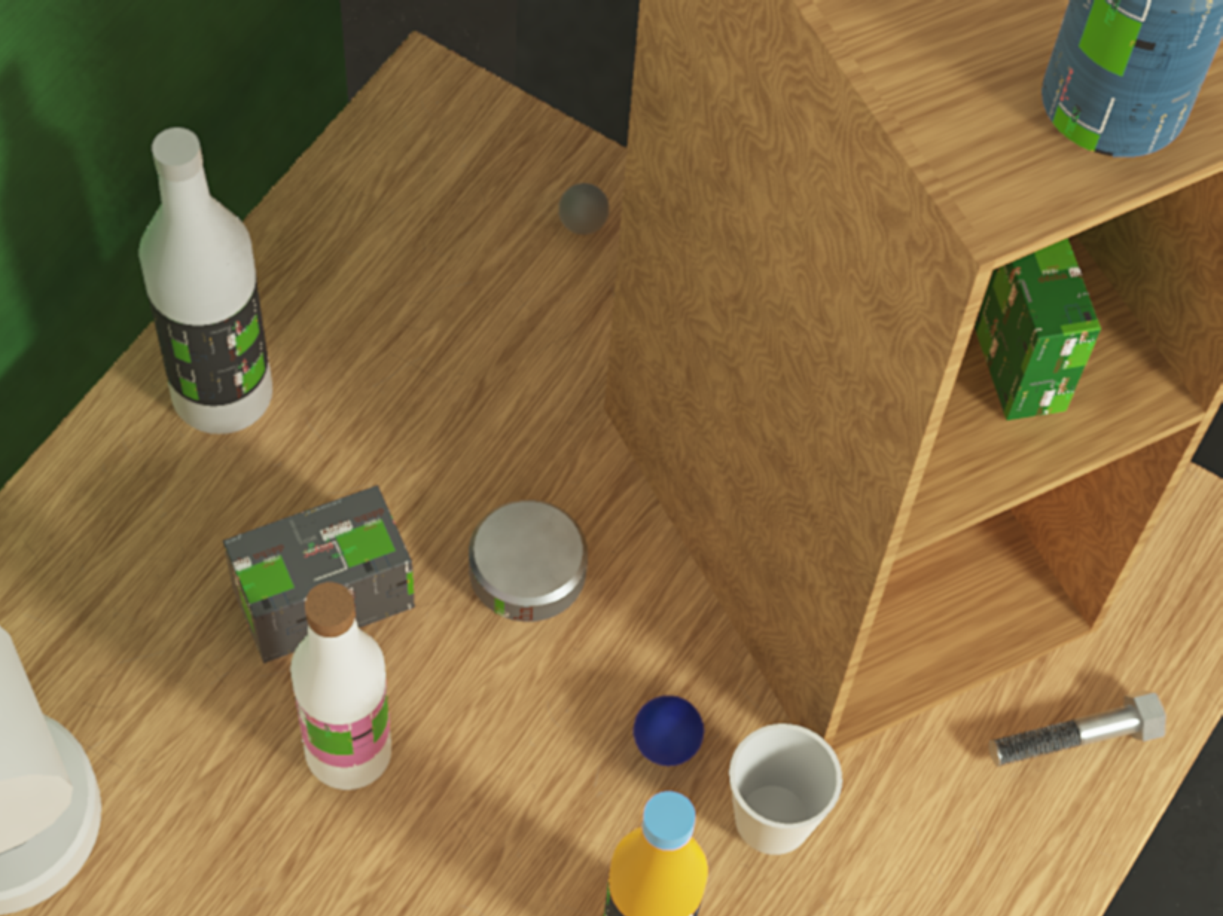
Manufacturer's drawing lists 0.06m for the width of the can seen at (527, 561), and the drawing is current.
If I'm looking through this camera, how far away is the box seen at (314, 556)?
about 1.18m
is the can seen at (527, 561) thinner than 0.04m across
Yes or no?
no
